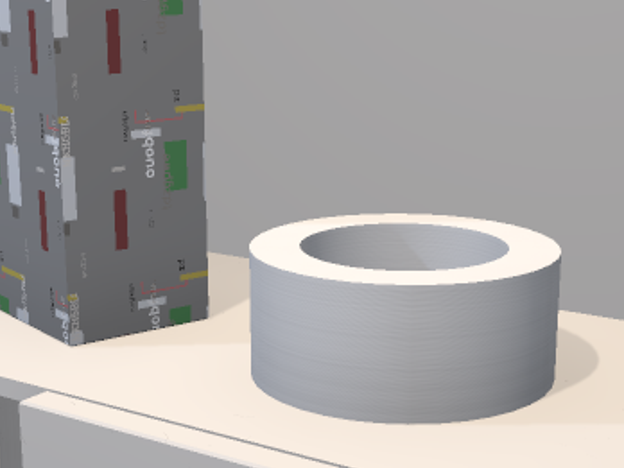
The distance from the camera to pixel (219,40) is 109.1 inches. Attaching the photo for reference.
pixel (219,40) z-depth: 109.1 inches.
